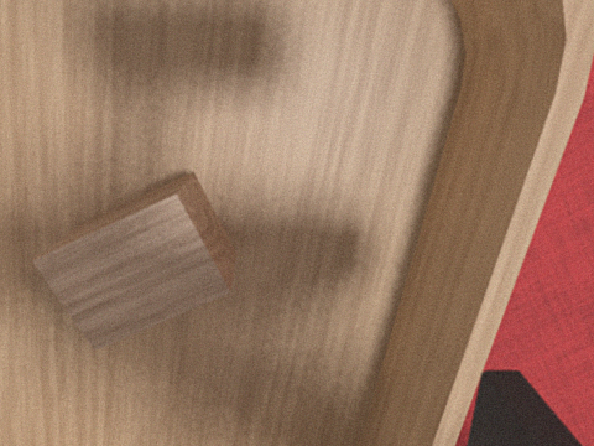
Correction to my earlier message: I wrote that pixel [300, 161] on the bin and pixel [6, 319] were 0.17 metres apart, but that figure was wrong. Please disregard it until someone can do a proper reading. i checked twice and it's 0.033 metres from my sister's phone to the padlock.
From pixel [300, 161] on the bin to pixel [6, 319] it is 0.144 metres.
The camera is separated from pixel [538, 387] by 0.217 metres.
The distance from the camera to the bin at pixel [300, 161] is 0.171 metres.
